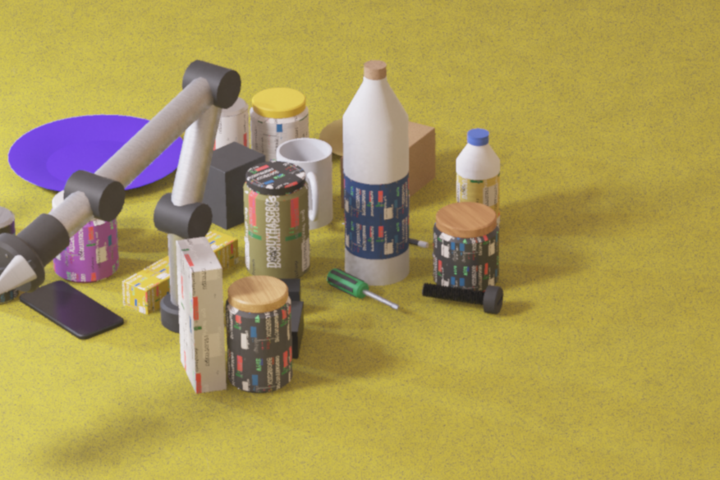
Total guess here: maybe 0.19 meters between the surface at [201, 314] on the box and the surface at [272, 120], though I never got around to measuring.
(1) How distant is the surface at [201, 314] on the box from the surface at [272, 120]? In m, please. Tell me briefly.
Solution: Looks like 0.63 meters.
